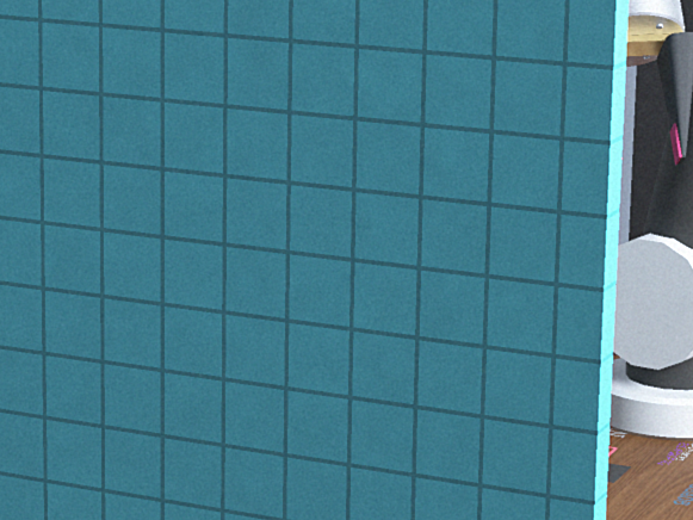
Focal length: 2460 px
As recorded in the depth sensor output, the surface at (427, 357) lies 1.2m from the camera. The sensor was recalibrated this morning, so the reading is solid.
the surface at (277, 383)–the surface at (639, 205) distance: 2.09m
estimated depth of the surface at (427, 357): 1.2m
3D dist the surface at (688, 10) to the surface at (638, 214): 0.28m
